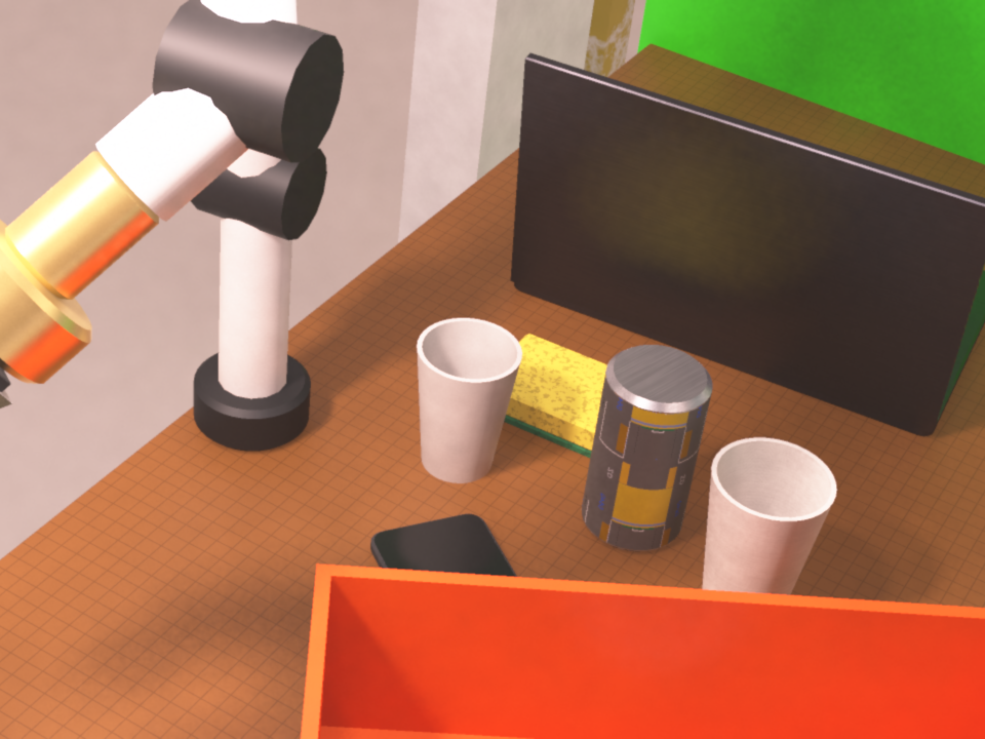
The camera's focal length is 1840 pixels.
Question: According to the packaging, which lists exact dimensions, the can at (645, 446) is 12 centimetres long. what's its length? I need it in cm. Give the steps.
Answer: Physical span = 12.0 cm (your figure)
Answer: 12.0 cm
